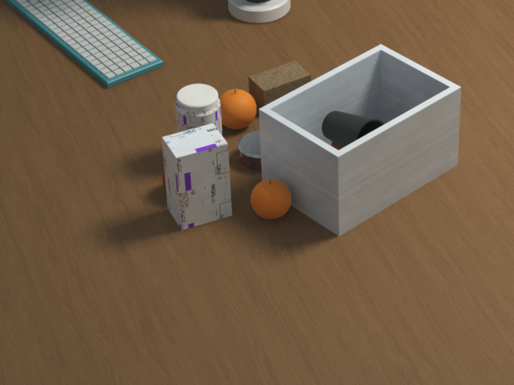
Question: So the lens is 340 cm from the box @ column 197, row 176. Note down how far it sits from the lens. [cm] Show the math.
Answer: Depth = 340.0 cm (as stated)
There's nothing to calculate: the depth is 340.0 cm.
